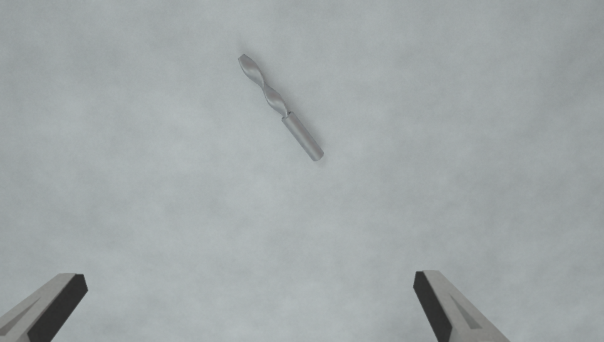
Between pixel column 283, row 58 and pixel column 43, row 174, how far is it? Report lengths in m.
Around 0.248 m
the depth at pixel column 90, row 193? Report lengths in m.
Around 0.332 m
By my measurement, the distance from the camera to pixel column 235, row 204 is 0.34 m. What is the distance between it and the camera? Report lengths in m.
0.34 m
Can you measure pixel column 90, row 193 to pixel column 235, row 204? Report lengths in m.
Around 0.138 m
